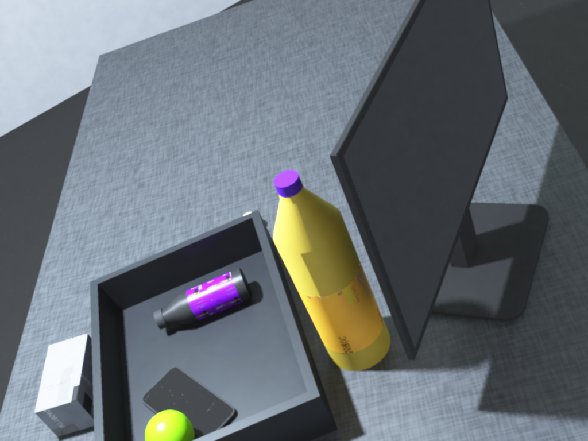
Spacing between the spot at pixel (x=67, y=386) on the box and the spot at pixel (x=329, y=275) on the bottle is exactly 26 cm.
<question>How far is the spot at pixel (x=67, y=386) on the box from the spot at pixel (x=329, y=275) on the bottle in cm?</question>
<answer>26 cm.</answer>
